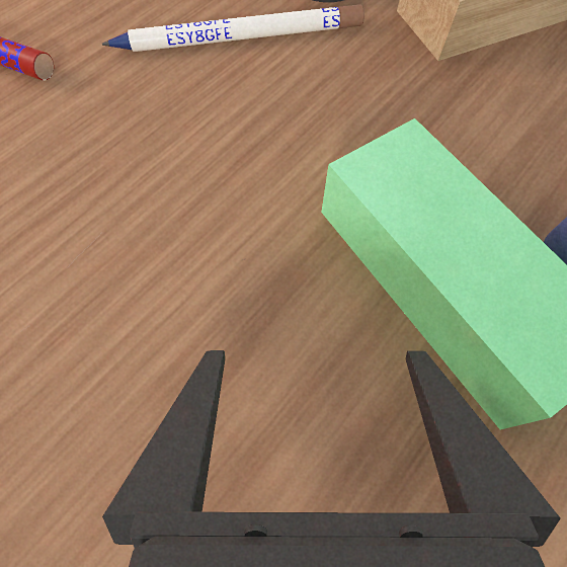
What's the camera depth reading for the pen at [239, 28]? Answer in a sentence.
It's about 24.5 cm away.
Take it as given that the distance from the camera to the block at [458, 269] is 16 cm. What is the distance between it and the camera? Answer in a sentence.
The camera is 16 cm from the block at [458, 269].
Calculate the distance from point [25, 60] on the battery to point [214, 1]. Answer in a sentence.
I get 12 cm.
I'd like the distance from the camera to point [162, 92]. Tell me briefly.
24.5 cm.
